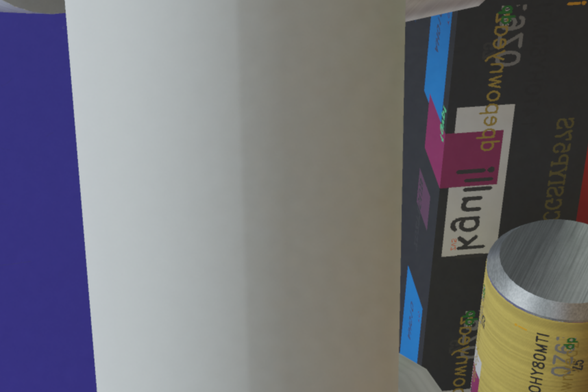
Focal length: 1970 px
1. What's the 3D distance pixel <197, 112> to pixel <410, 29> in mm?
333 mm.
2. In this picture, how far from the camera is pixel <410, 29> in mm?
729 mm.
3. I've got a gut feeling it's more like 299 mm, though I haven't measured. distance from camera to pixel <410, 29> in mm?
729 mm.
